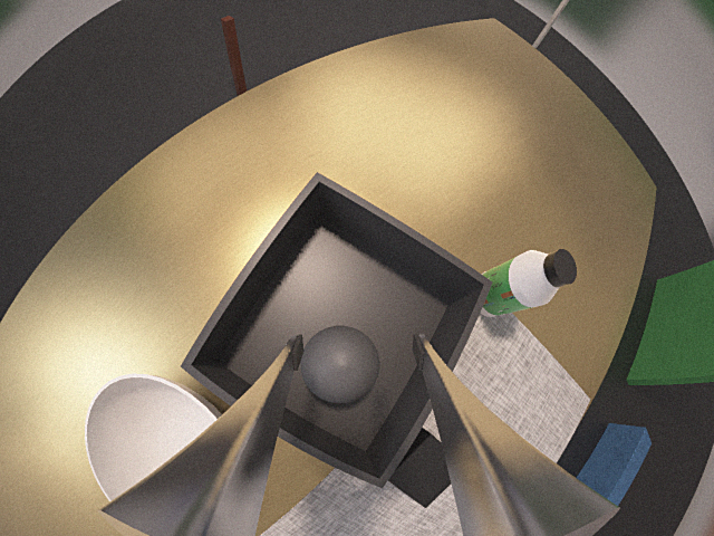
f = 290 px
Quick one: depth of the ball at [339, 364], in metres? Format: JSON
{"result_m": 0.204}

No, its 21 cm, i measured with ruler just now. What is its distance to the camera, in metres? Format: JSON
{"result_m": 0.21}

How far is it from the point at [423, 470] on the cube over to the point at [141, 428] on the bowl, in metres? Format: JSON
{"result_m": 0.29}

